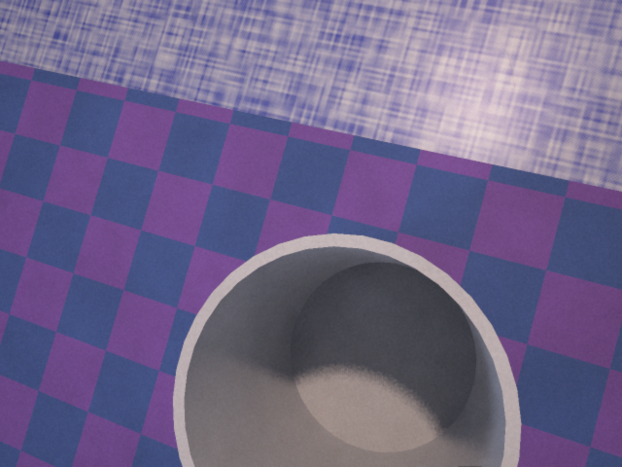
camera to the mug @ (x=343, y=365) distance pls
Depth: 19.3cm.
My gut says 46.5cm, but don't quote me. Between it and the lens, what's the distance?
I'd estimate 19.3cm.
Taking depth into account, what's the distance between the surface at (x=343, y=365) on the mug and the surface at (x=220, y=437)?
It's about 7.3cm.
